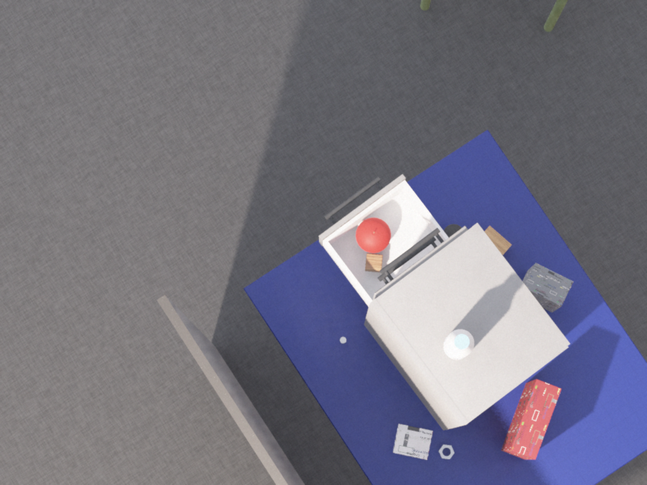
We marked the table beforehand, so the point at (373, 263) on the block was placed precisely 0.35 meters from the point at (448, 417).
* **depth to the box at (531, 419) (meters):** 2.92
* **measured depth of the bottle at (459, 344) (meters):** 2.57
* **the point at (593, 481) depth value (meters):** 3.07
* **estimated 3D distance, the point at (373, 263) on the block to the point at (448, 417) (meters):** 0.35
